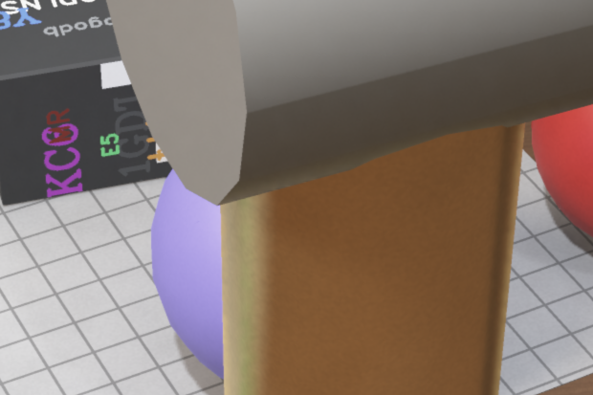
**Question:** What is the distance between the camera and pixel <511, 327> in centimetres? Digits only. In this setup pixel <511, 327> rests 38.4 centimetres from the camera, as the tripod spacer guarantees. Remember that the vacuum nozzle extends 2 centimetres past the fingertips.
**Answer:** 38.4

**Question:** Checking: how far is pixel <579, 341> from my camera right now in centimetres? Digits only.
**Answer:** 38.1

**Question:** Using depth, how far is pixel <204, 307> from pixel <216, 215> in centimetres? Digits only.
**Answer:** 1.6

